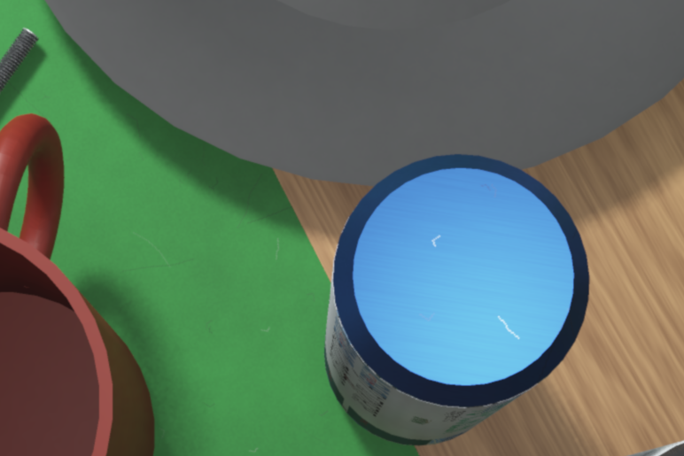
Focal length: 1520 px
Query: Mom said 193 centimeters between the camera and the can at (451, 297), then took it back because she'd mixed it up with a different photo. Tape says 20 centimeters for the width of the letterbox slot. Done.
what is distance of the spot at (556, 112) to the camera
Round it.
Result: About 44 centimeters.
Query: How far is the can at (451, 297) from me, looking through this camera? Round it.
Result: About 31 centimeters.
